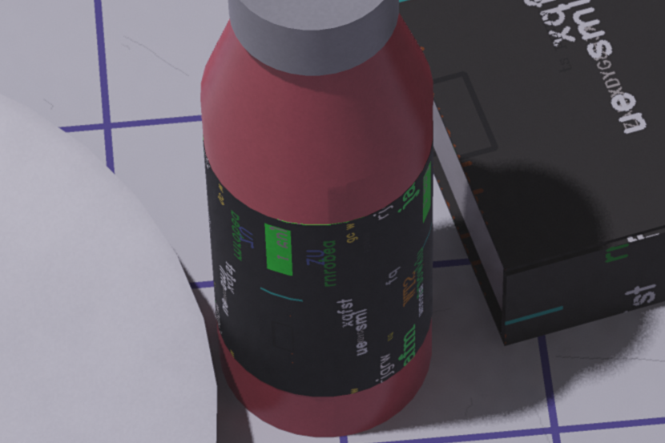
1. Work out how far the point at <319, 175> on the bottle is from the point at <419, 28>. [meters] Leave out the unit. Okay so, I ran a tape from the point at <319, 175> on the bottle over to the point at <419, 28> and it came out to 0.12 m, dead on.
0.12
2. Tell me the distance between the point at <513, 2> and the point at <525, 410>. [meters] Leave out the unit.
0.099
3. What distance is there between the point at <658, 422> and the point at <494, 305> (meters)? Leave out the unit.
0.049
